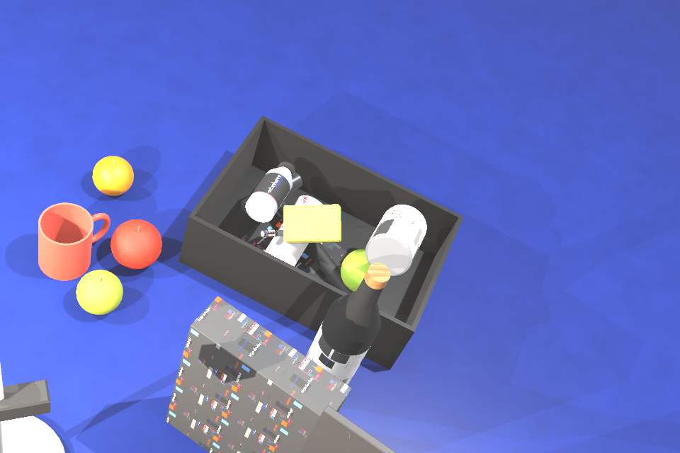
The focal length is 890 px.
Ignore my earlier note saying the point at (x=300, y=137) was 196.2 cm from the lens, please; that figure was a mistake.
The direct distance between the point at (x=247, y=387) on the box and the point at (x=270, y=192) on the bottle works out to 40.7 cm.
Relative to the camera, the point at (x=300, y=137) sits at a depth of 149.4 cm.
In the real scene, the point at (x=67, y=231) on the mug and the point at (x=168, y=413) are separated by 34.1 cm, point to point.
